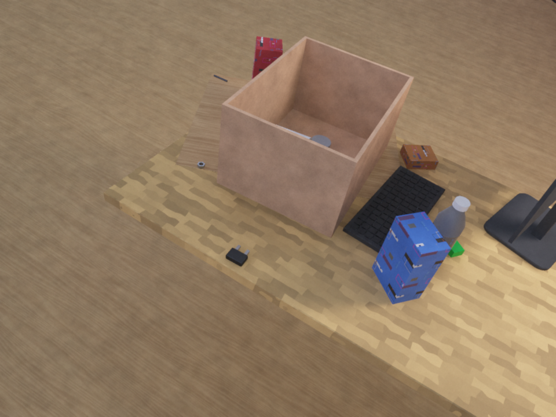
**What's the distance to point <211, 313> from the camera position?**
about 1625 mm

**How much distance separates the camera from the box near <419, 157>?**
about 1244 mm

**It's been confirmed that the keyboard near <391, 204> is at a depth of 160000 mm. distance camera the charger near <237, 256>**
about 950 mm

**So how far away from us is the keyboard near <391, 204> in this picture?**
Roughly 1119 mm. The 160000 mm figure must have the wrong number or unit.

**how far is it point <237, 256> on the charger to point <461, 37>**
about 3309 mm

